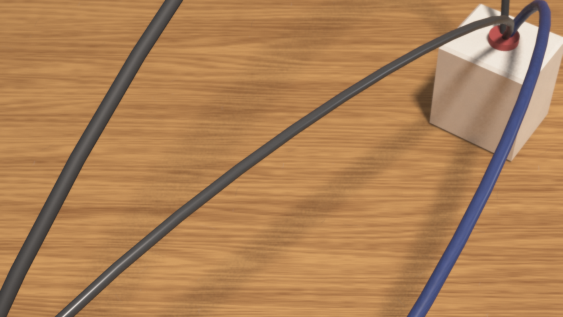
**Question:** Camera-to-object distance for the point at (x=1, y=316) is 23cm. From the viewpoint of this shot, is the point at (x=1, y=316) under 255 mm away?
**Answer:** Yes

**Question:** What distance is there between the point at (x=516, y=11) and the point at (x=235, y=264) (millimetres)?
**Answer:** It comes to 250 mm.

